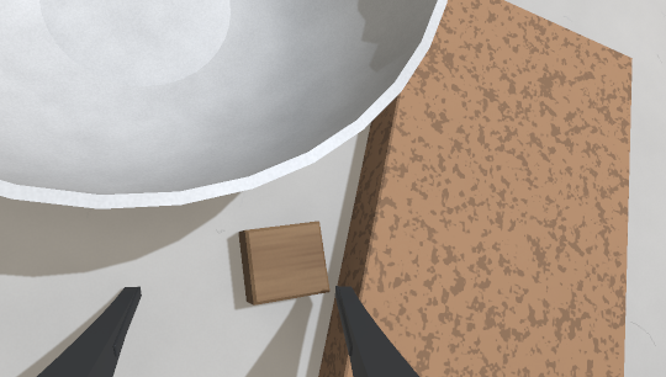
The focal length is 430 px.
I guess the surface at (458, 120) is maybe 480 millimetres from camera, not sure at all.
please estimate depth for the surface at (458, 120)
Roughly 198 millimetres.
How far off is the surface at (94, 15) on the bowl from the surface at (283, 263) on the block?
Roughly 126 millimetres.
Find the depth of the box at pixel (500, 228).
Roughly 198 millimetres.
